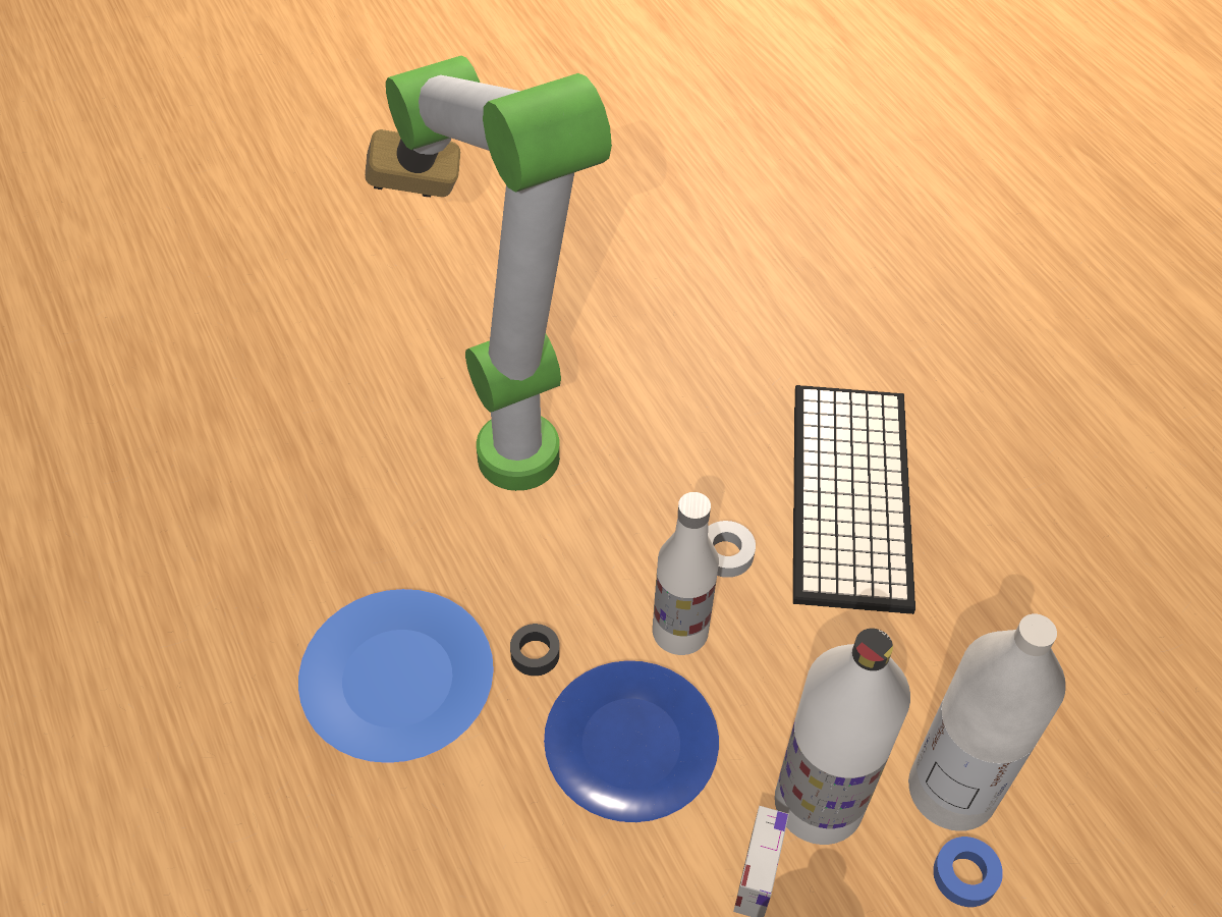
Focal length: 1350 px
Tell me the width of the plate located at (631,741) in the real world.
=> roughly 0.173 m
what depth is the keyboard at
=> roughly 1.519 m
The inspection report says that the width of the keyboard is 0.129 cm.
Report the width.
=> 0.129 cm can't be right. It looks like about 0.129 m.
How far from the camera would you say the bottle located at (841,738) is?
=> roughly 1.113 m
